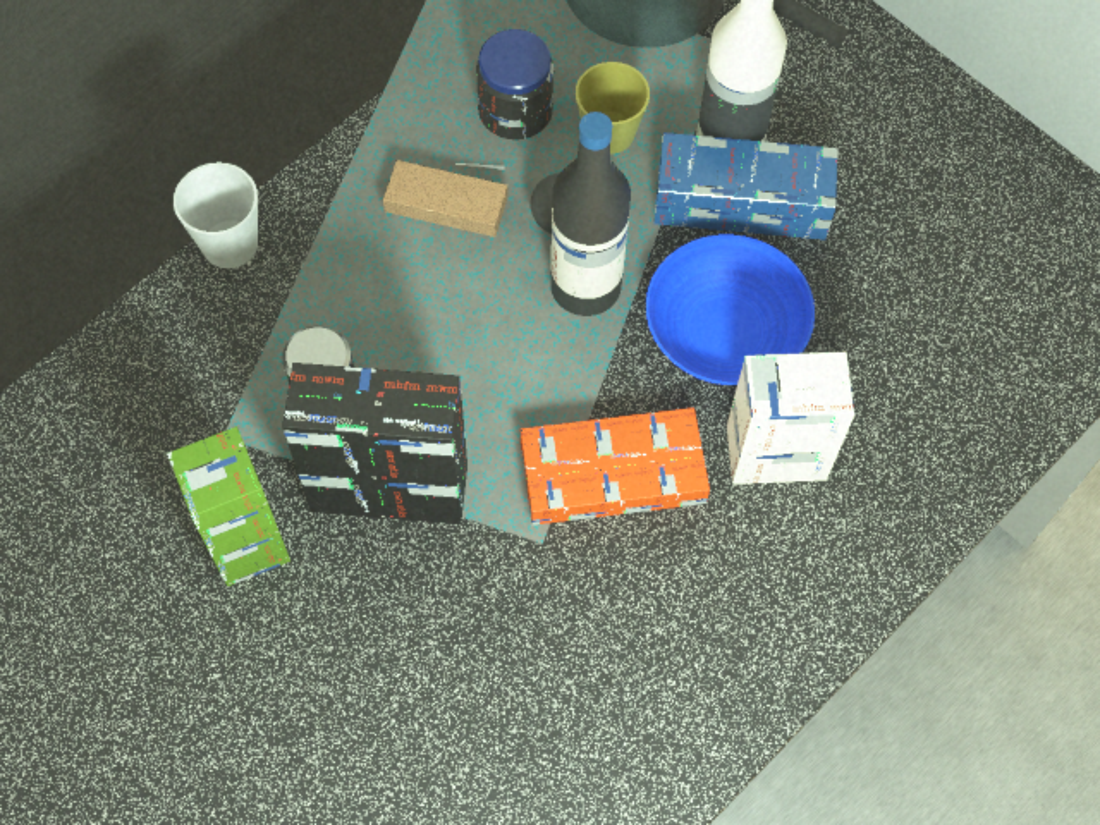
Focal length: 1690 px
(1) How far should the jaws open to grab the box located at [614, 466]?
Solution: 10 cm.
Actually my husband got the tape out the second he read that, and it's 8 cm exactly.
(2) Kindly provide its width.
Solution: 8 cm.
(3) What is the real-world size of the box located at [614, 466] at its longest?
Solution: 15 cm.
